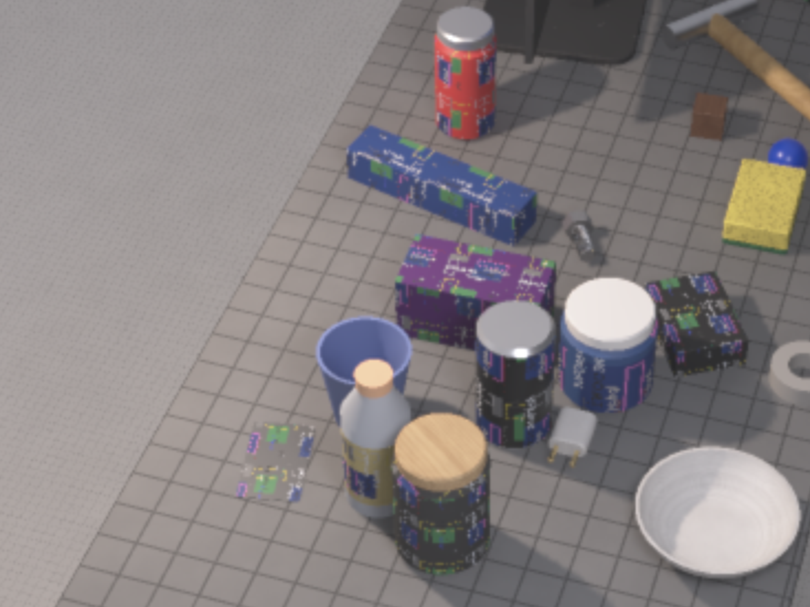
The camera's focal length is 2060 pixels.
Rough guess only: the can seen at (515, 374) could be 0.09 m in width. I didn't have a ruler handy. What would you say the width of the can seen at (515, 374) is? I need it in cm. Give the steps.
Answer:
Distance: about 172.2 cm
Endpoints: (477, 374), (552, 374)
Apparent size = 552 - 477 = 75 px
Physical size = distance * apparent size / focal length = 172.2 * 75 / 2060 = 6.3 cm
